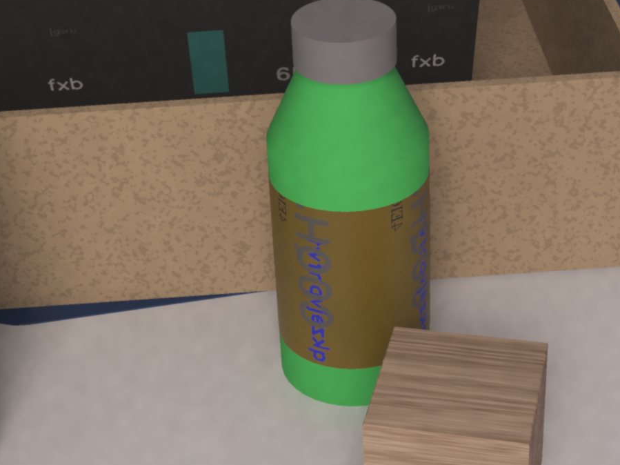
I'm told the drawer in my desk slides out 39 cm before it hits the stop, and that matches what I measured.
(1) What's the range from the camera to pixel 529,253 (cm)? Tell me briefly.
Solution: Pixel 529,253 has a depth from the camera of 53.5 cm.
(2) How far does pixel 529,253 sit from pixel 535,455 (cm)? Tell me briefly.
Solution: From pixel 535,455 to pixel 529,253 it is 12.1 cm.
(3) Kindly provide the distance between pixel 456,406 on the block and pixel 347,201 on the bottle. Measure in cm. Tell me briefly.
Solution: Between pixel 456,406 on the block and pixel 347,201 on the bottle, the distance is 6.9 cm.
